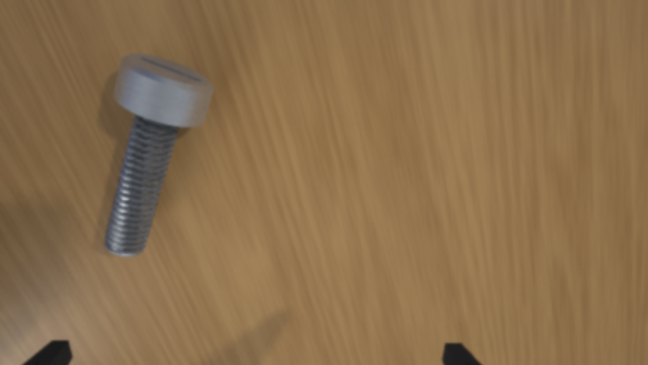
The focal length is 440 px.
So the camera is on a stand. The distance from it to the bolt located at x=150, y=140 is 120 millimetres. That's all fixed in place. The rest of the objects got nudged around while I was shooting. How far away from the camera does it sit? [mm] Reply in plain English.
120 millimetres, as you mentioned.
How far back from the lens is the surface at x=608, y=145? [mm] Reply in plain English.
Depth: 145 millimetres.
